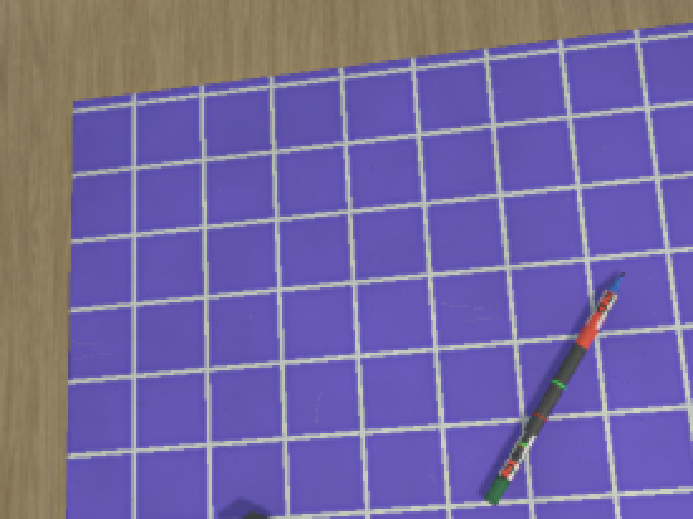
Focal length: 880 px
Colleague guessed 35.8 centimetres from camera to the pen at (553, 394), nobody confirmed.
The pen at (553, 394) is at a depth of 45.3 centimetres.
